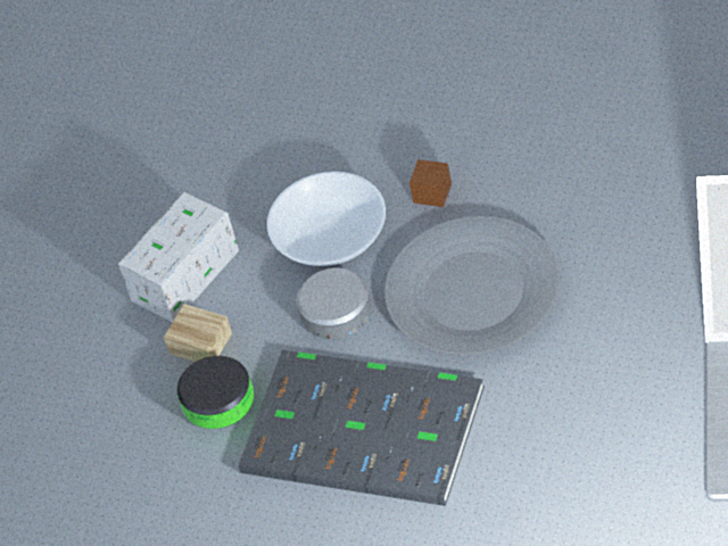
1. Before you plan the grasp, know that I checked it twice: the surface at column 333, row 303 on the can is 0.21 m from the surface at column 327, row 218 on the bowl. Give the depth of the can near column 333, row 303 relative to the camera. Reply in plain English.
The z-distance from the camera to the can near column 333, row 303 is 4.24 m.
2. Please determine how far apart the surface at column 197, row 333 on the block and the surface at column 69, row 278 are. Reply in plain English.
As the crow flies, the surface at column 197, row 333 on the block to the surface at column 69, row 278 is 0.28 m.
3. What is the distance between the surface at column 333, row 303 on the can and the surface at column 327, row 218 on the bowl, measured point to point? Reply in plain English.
The direct distance between the surface at column 333, row 303 on the can and the surface at column 327, row 218 on the bowl works out to 0.21 m.
